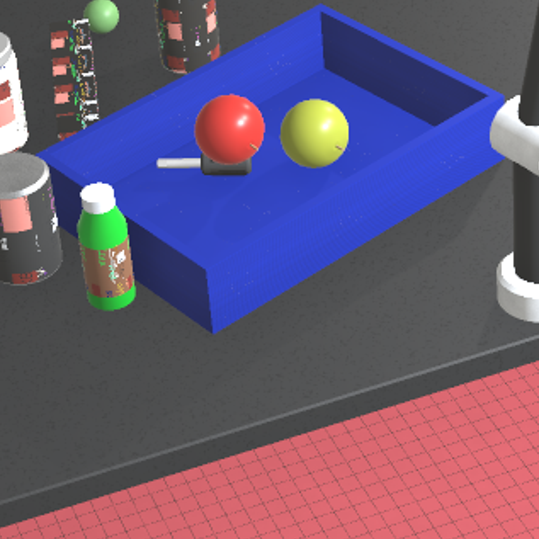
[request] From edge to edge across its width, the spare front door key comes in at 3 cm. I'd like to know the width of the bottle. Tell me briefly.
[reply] roughly 5 cm
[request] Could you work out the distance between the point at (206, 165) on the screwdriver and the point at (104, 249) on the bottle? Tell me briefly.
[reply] They're about 22 cm apart.
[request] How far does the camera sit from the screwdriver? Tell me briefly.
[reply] Somewhere near 208 cm.
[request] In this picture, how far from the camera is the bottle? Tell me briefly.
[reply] It's roughly 191 cm from the lens.
